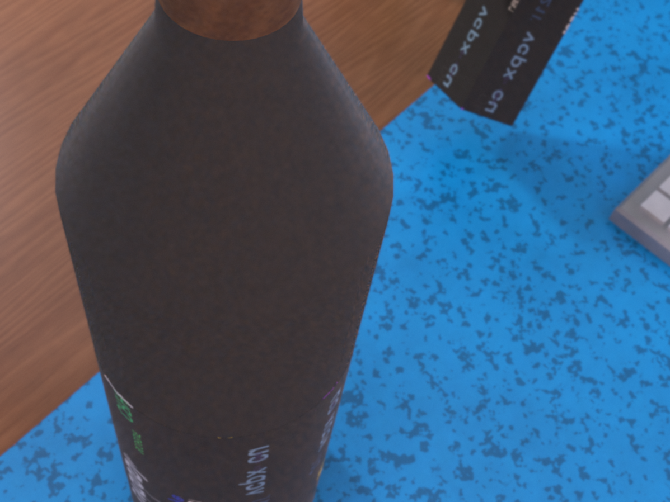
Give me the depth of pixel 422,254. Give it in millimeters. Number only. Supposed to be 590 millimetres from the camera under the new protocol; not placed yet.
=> 518
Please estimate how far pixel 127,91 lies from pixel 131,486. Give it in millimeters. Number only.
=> 235
